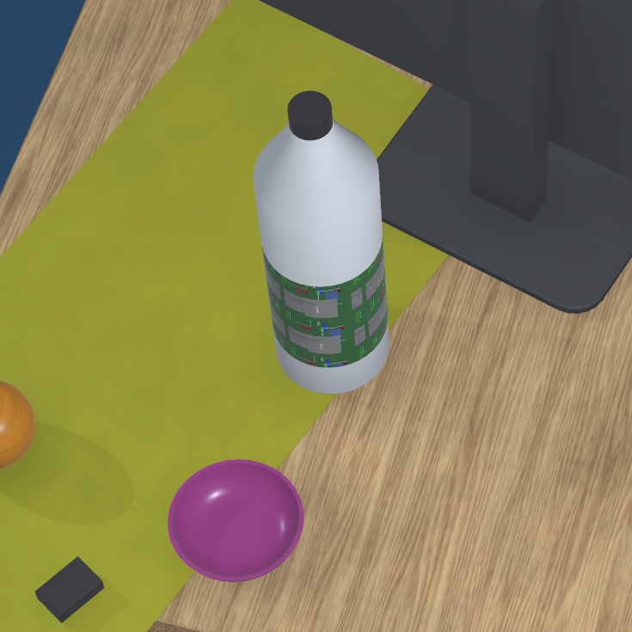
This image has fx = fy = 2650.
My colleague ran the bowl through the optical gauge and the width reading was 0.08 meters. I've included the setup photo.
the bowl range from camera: 1.59 meters.
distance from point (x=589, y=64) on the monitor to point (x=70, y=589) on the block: 0.43 meters.
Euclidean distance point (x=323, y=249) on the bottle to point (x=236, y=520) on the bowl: 0.19 meters.
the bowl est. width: 0.08 meters.
